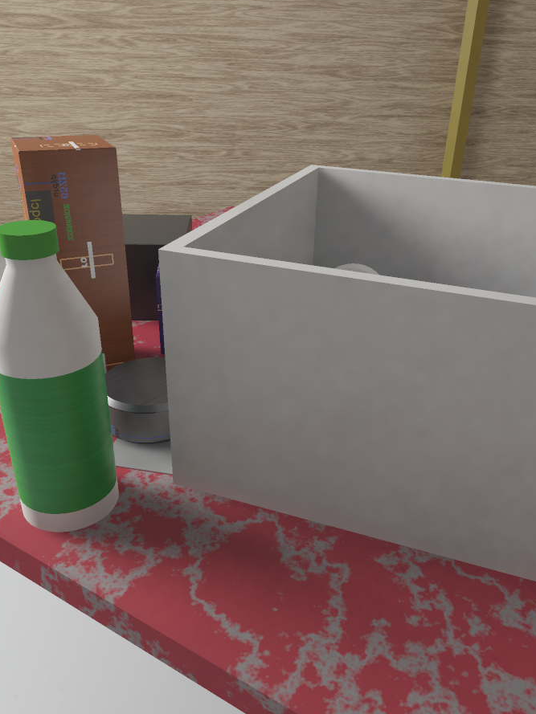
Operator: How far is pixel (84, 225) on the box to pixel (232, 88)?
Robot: 264.6 cm
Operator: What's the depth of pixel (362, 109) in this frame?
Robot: 296.2 cm
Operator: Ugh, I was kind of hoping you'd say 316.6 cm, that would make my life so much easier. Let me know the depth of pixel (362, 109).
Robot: 296.2 cm
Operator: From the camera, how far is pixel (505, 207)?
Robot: 54.7 cm
